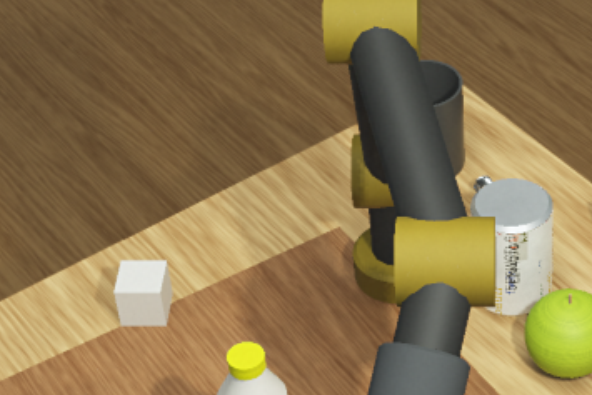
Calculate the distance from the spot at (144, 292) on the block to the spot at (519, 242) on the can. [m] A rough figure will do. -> 0.3 meters
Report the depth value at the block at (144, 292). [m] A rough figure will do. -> 1.7 meters
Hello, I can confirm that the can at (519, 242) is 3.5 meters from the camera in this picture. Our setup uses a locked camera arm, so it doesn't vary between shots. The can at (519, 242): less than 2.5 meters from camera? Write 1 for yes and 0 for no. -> 0
